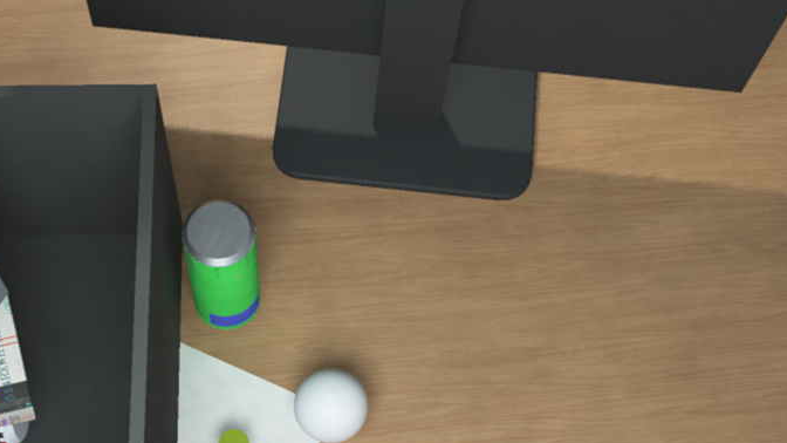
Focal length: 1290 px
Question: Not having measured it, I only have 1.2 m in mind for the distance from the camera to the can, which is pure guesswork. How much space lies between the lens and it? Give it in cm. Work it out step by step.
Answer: Real size ≈ 5.0 cm
Edges: (189, 271), (257, 258)
Apparent size = √((257 − 189)² + (271 − 258)²) = 69 px
Distance from the camera = focal length × real size / apparent size = 1290 × 5.0 / 69 = 93.5 cm
